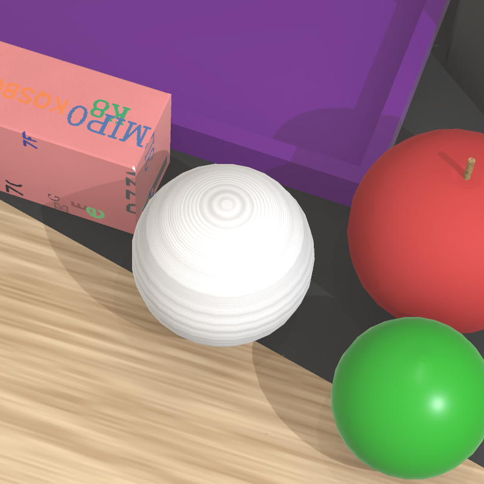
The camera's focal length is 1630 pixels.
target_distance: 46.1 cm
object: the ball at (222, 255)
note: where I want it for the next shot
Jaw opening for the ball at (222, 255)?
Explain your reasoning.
Depth ≈ 58.0 cm
Edge pixels: (132, 255), (314, 255)
Size in the image = 314 - 132 = 182 px
Physical size = depth × size in the image / focal length = 58.0 × 182 / 1630 = 6.5 cm
